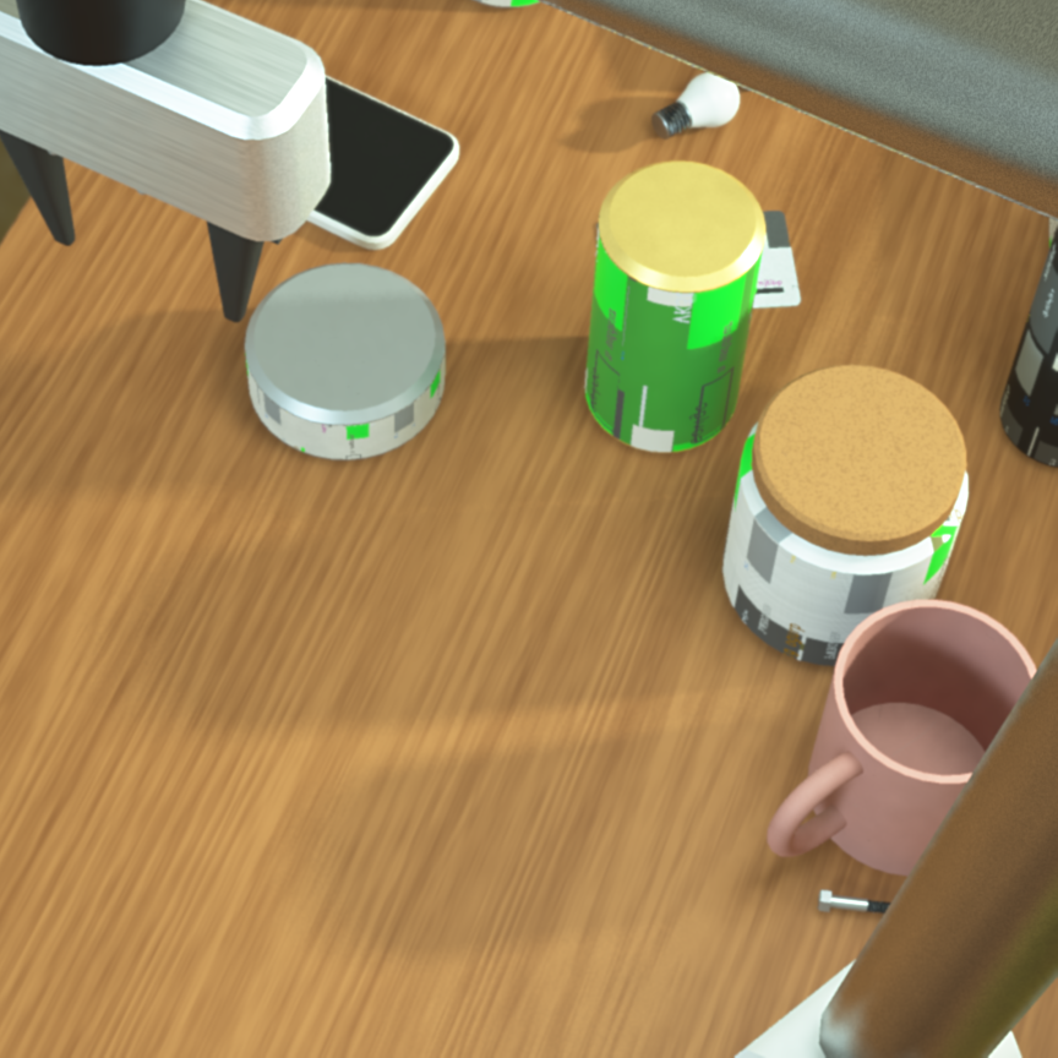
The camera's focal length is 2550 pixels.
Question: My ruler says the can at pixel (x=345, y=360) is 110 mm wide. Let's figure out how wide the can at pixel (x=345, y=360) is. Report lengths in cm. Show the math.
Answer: Real size ≈ 11.0 cm (from the question)
There's nothing to calculate: the width is 11.0 cm.
